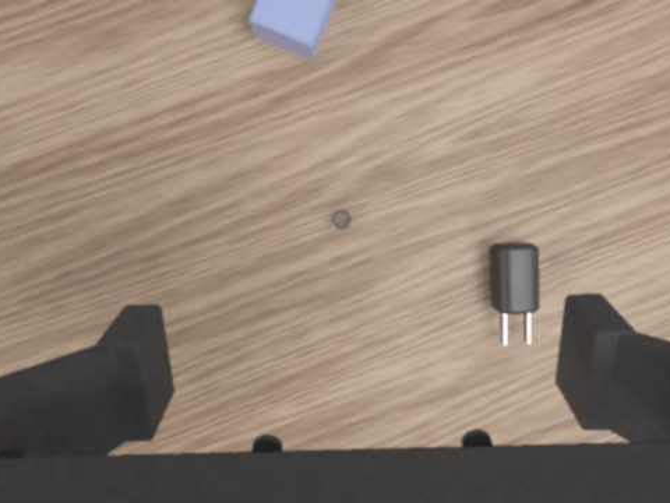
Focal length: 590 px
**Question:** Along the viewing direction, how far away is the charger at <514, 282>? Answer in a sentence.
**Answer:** Seen from the camera, the charger at <514, 282> lies at a depth of 294 millimetres.

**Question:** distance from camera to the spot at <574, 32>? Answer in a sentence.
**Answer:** Along the camera's viewing axis, the spot at <574, 32> is 306 millimetres out.

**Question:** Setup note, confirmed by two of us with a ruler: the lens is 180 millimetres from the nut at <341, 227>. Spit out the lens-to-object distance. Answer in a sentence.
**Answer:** The range from the camera to the nut at <341, 227> is 180 millimetres.

